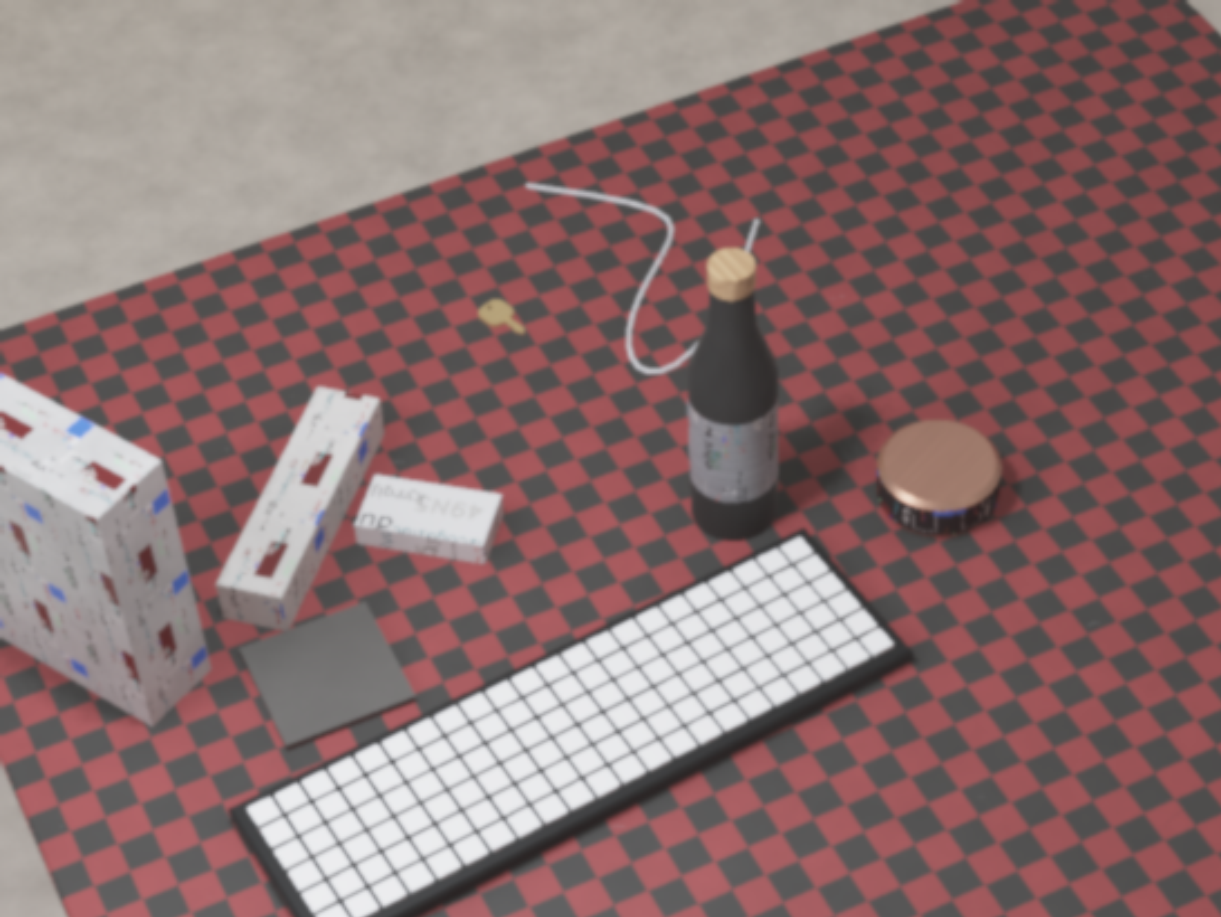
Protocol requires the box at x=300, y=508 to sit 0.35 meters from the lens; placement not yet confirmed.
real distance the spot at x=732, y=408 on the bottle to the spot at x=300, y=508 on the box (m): 0.31
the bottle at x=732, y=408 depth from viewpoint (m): 1.8
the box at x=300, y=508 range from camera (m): 1.88
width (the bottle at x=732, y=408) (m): 0.06
